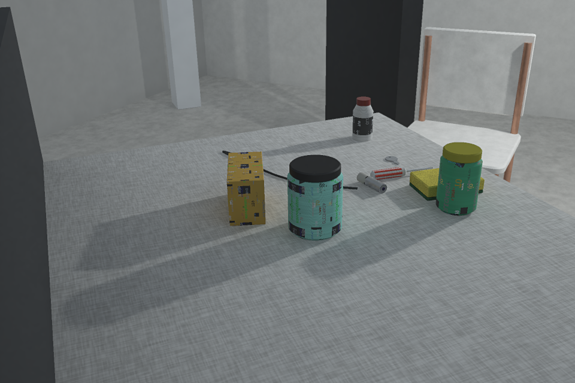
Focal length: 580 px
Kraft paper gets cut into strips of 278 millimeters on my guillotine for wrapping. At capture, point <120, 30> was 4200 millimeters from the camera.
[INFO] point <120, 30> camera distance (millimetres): 4200
